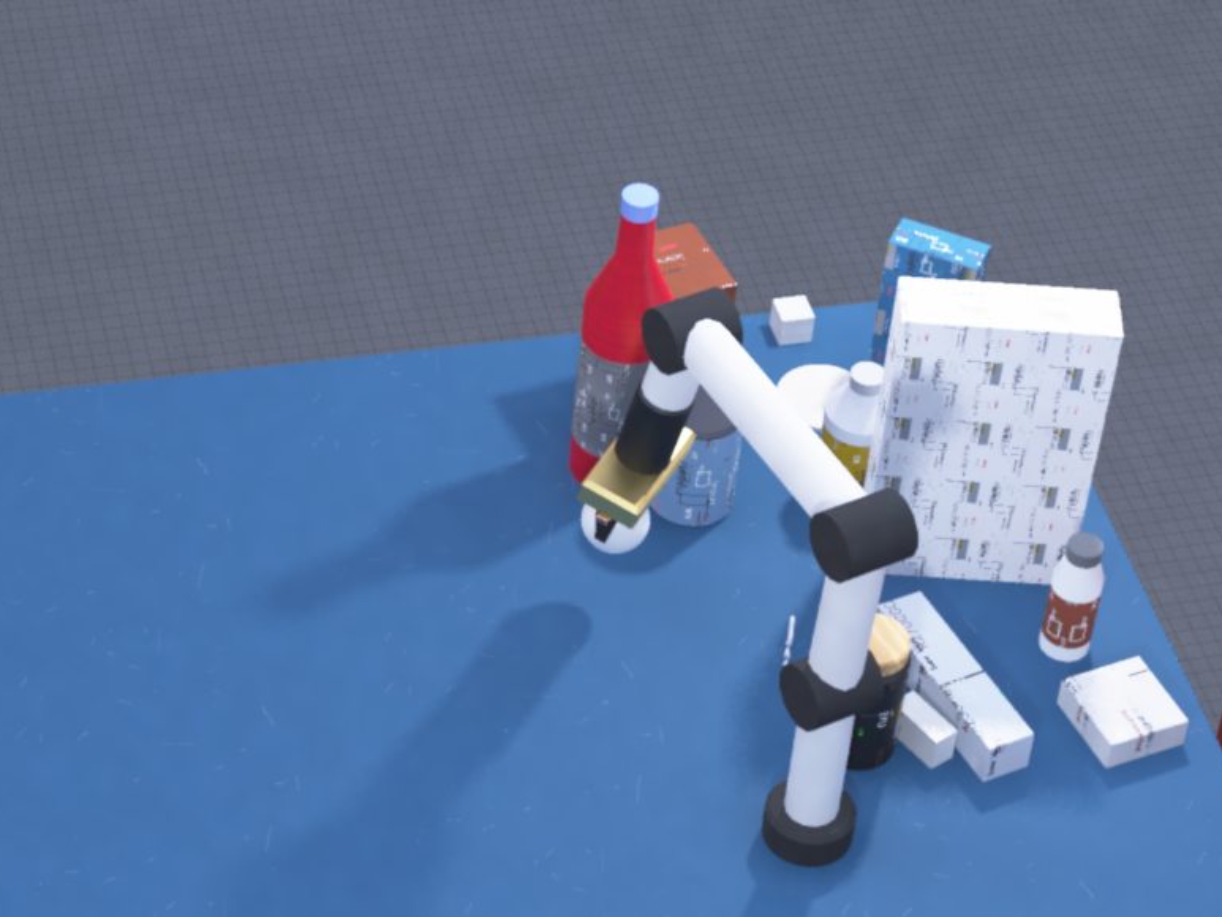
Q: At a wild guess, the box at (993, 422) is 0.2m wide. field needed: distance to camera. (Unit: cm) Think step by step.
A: True size ≈ 18.8 cm
Edges: (878, 412), (1098, 448)
Apparent size = √((1098 - 878)² + (448 - 412)²) = 223 px
Focal length ≈ 3970 px
Depth = focal length × true size / apparent size = 3970 × 18.8 / 223 = 334.7 cm
